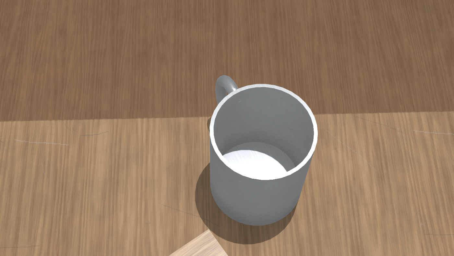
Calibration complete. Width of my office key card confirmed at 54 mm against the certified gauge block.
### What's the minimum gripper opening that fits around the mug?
78 mm

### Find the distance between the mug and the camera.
Maybe 601 mm.

